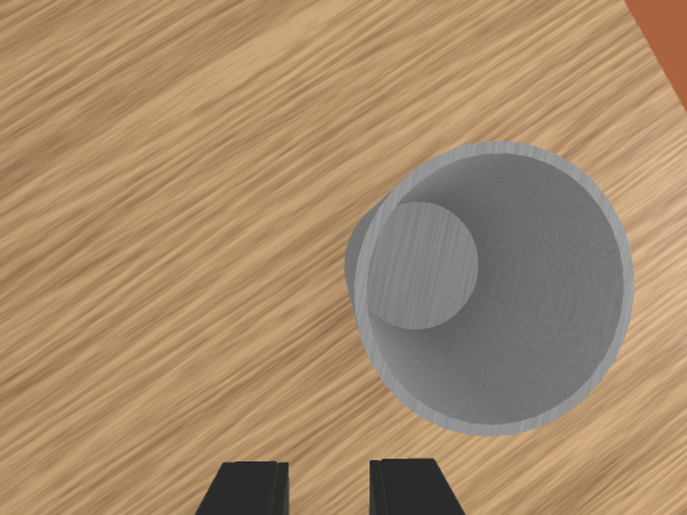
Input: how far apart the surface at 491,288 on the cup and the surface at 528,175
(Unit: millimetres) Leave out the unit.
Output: 62
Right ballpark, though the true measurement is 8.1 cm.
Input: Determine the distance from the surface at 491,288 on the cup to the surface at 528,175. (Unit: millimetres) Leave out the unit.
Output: 81
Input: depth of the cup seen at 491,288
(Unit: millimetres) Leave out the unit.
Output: 305
